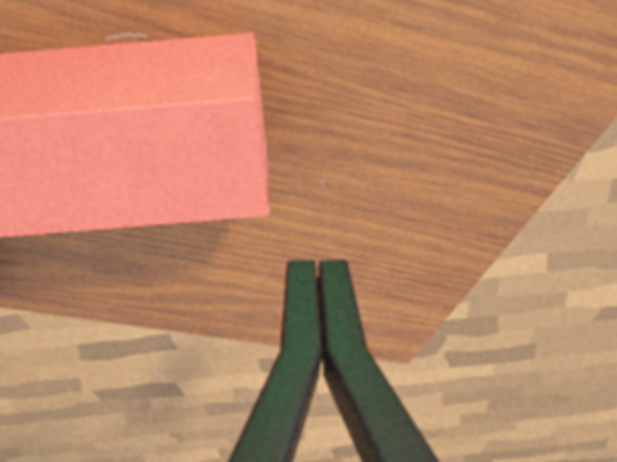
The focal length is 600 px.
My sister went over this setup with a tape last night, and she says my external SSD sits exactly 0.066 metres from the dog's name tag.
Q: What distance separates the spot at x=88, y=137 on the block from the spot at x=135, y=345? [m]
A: roughly 0.138 metres
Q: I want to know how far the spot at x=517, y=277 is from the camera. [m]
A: roughly 0.239 metres
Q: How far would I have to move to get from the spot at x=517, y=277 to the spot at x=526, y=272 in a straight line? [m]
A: roughly 0.004 metres
